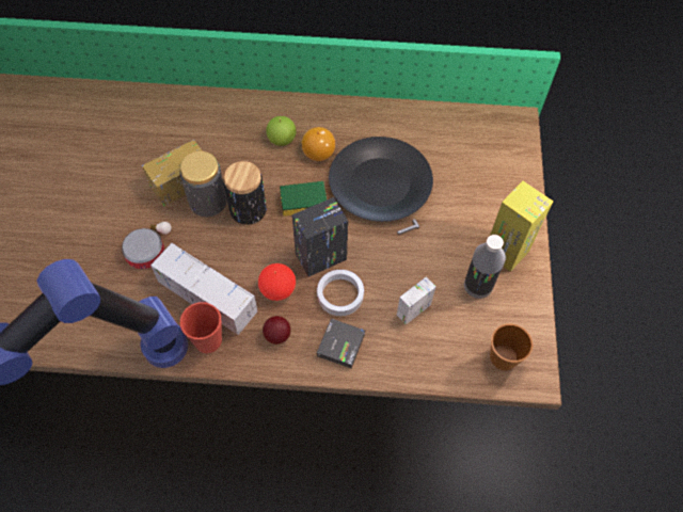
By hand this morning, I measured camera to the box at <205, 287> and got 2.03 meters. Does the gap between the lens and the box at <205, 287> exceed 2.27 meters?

no

